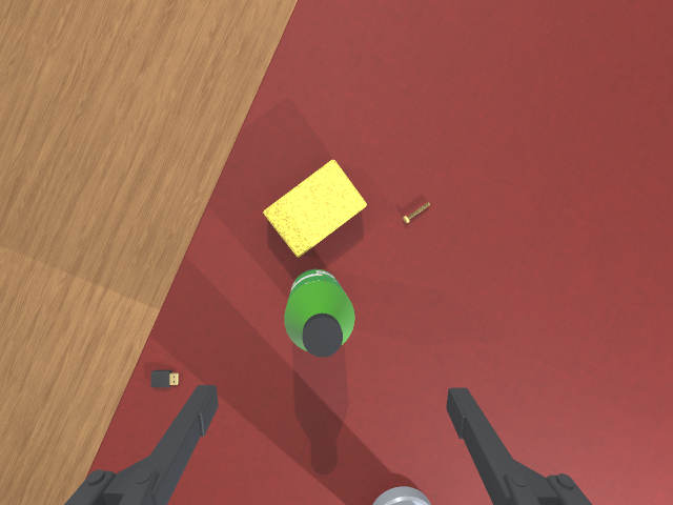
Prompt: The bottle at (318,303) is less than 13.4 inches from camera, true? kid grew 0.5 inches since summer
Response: Yes

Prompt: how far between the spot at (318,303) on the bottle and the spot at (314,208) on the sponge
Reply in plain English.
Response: My estimate is 5.5 inches.

